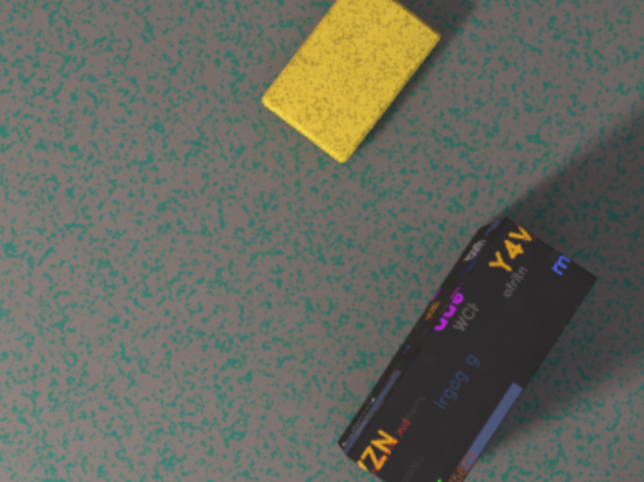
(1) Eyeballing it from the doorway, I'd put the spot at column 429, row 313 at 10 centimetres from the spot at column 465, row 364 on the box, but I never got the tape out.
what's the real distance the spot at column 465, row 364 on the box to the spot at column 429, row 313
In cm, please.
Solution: roughly 13 centimetres
